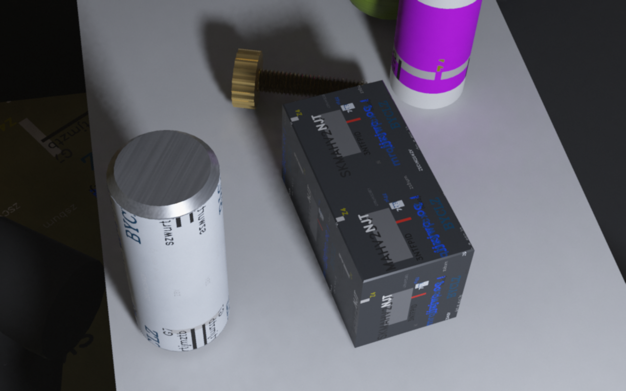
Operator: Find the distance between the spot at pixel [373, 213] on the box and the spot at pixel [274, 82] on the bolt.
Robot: around 157 millimeters
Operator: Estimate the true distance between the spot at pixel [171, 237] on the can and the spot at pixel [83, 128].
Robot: around 893 millimeters
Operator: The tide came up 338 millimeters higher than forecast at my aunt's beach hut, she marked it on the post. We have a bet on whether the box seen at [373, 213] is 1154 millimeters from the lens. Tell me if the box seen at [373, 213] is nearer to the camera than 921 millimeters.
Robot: yes
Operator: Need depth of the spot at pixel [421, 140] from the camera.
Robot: around 667 millimeters
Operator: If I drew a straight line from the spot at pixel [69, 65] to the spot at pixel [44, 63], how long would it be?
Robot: around 28 millimeters
